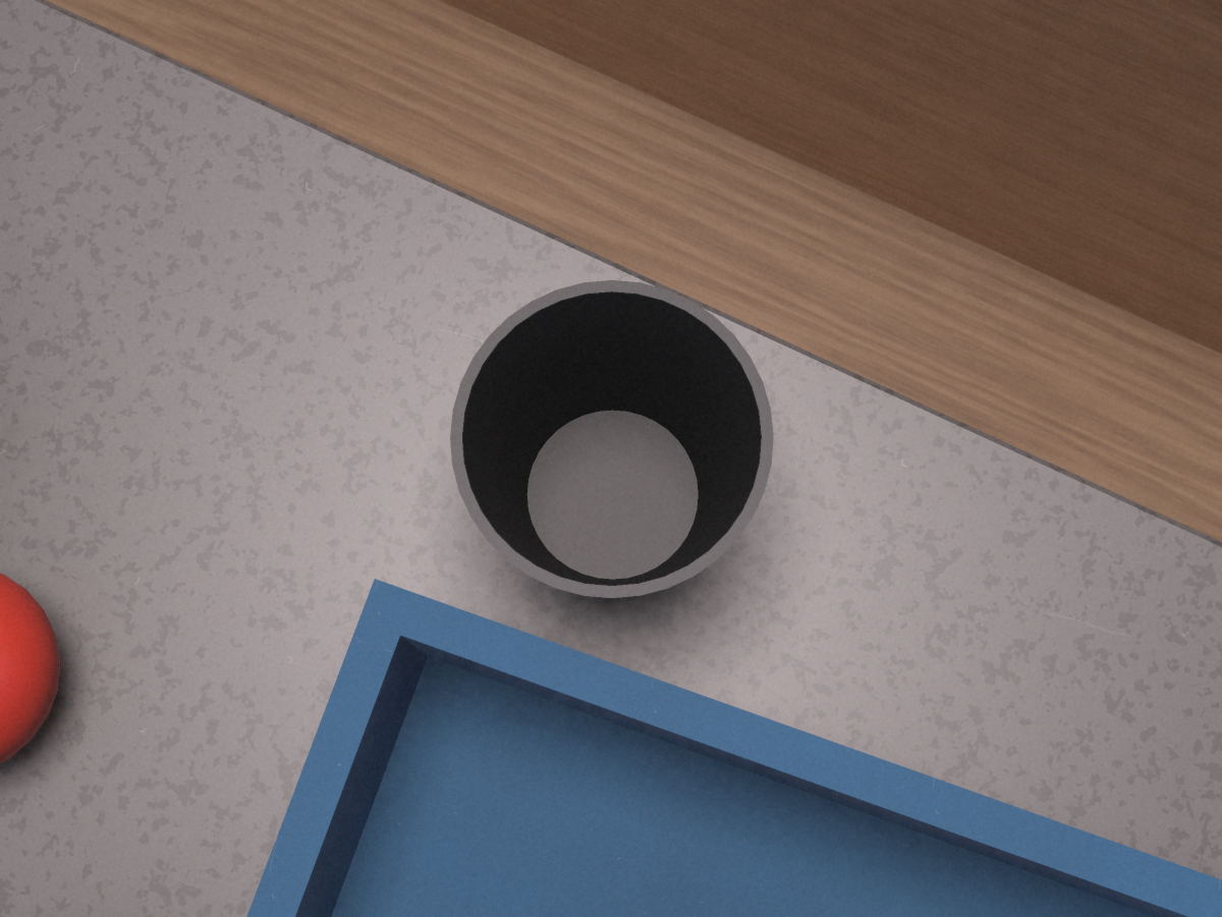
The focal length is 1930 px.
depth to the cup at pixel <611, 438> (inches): 22.6
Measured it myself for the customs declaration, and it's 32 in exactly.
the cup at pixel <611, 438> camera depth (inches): 32
